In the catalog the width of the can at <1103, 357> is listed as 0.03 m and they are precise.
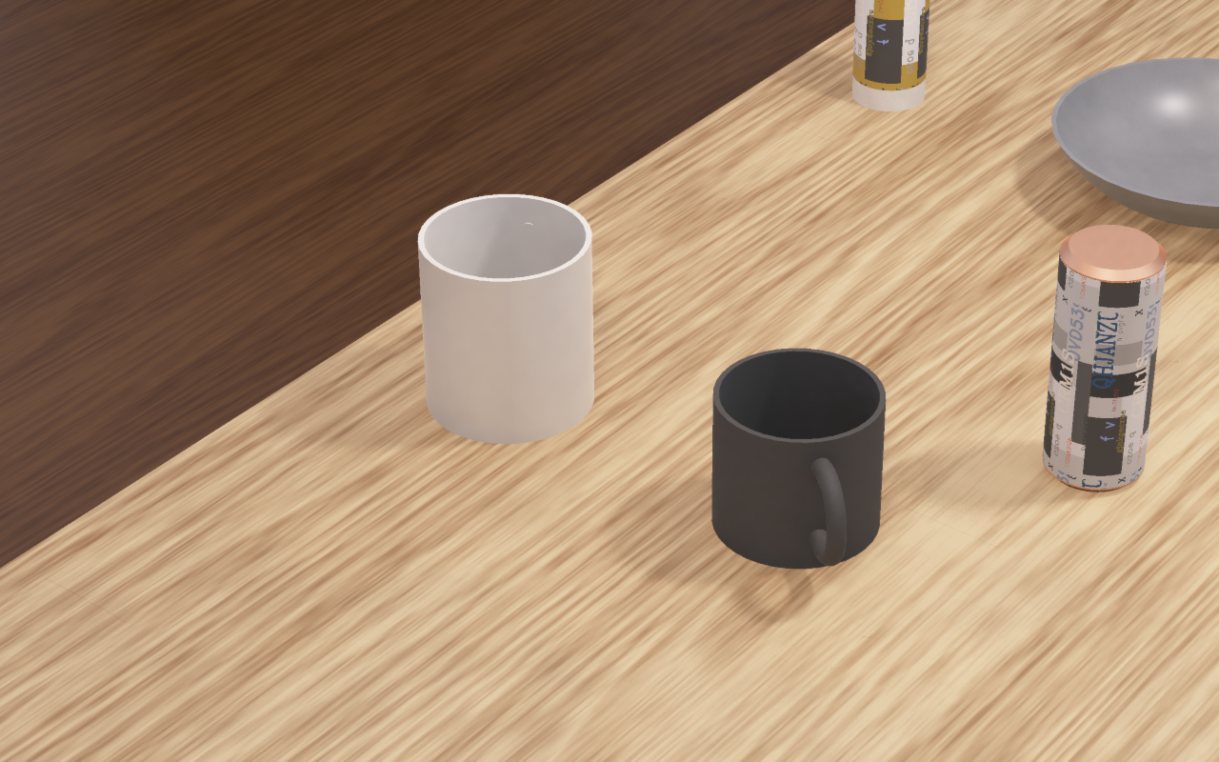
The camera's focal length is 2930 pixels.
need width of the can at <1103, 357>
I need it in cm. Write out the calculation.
Real size = 3.0 cm (given)
There's nothing to calculate: the width is 3.0 cm.
